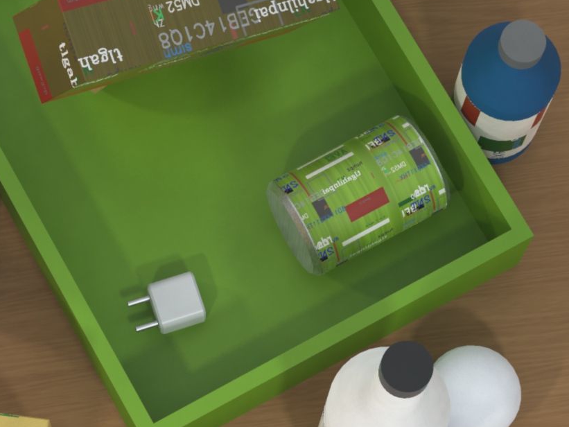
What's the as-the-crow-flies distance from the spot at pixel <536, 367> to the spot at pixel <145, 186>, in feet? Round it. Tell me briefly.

I get 1 ft.

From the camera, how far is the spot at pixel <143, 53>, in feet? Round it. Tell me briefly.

That's 5 ft.

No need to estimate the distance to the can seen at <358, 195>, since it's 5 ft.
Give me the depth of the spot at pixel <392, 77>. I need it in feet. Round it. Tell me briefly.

5 ft from the camera.

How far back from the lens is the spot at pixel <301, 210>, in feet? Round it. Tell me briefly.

5 ft from the camera.

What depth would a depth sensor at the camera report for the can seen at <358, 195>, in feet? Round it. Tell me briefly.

5 ft from the camera.

